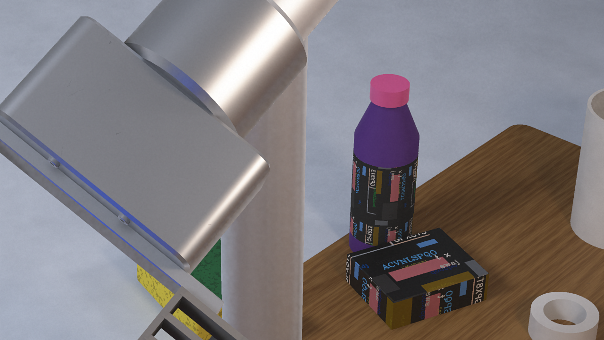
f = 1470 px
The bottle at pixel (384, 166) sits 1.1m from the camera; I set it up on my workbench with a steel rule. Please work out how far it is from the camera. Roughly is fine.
1.1m
